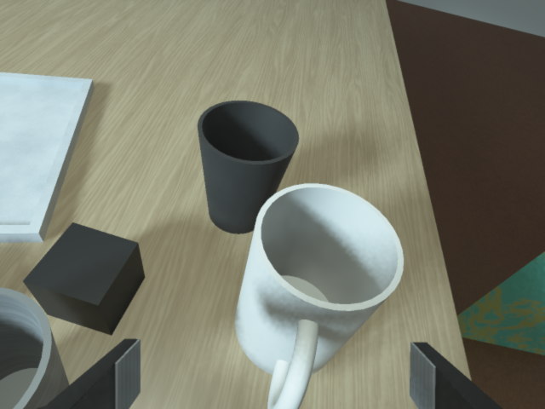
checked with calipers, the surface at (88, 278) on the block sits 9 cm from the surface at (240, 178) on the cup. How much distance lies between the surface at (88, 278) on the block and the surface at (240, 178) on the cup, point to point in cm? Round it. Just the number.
9
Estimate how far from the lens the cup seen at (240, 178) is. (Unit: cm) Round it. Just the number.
19
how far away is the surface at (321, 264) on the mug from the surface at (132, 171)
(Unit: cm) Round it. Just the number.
16
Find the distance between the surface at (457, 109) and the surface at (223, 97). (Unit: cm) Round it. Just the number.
211
